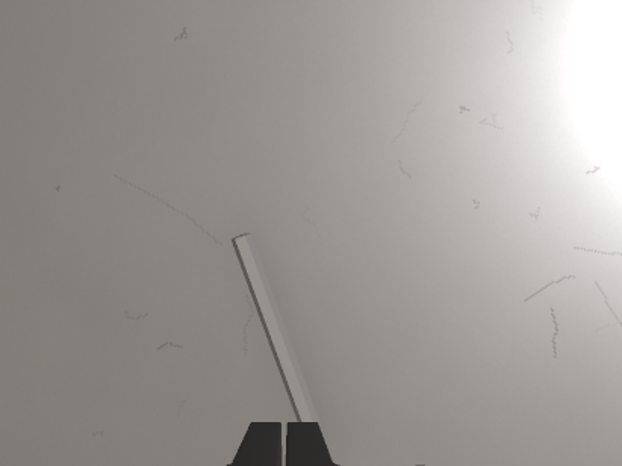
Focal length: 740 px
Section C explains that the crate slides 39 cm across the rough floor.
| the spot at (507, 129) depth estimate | 17.7 cm. |
